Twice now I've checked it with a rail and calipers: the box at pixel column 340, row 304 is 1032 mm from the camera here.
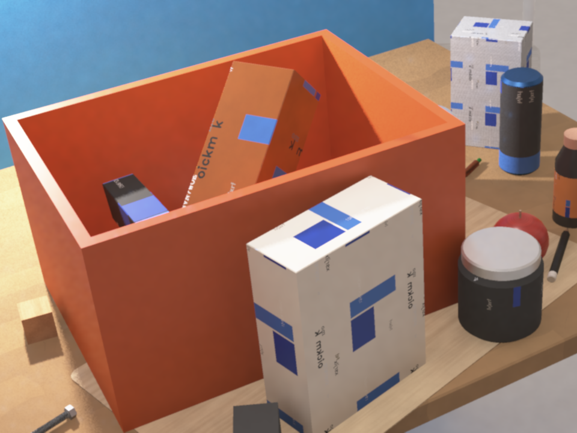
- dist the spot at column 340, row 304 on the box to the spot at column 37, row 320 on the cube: 408 mm.
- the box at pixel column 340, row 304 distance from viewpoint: 1032 mm.
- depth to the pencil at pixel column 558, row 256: 1300 mm.
